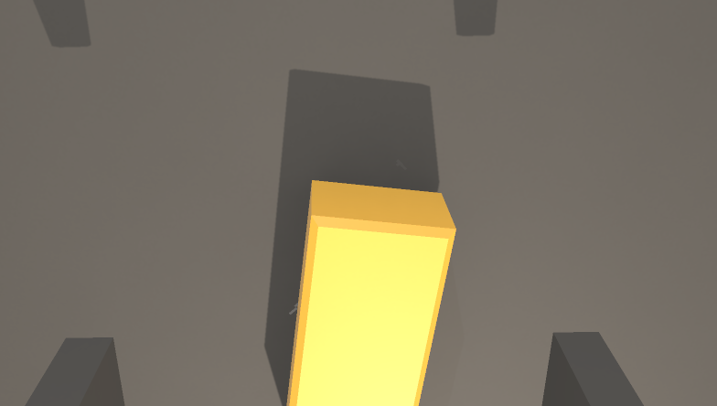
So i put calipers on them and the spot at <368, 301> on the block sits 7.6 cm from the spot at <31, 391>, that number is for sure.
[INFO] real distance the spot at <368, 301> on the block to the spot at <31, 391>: 7.6 cm
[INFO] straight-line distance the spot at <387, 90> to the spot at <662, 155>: 5.2 cm
